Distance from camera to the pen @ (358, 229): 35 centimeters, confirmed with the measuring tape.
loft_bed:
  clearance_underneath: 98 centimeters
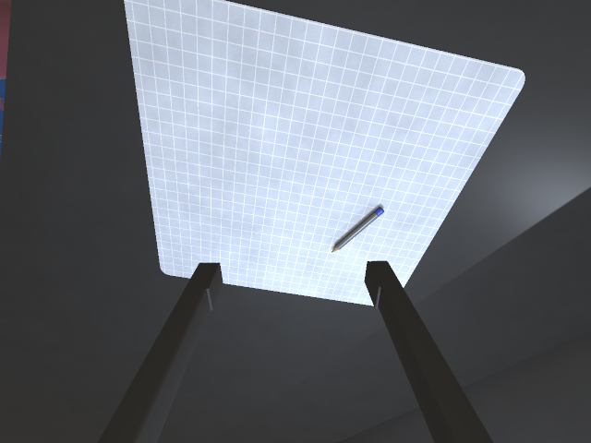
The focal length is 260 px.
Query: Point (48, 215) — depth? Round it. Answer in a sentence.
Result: It's 36 centimeters away.
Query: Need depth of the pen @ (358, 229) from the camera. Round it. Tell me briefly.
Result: 35 centimeters from the camera.
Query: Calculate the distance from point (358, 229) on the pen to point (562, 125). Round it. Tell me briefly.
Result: 25 centimeters
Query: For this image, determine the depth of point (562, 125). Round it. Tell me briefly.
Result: Depth: 28 centimeters.
